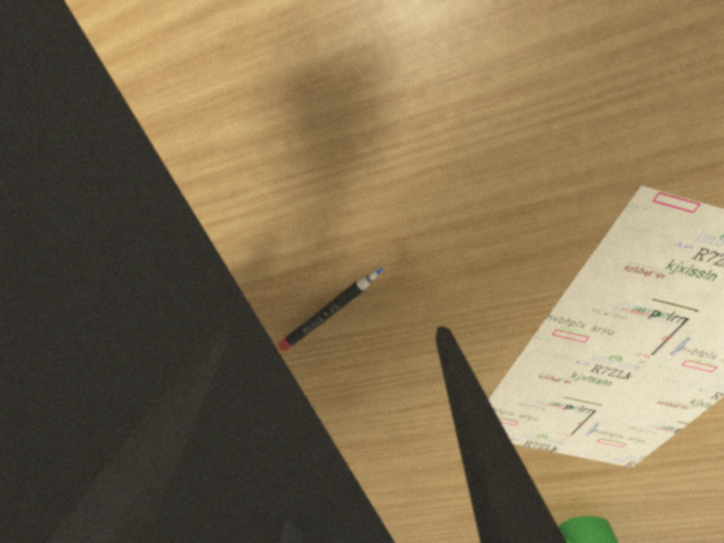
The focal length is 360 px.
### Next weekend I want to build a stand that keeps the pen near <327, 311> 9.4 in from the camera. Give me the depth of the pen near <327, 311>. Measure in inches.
approximately 11.7 in

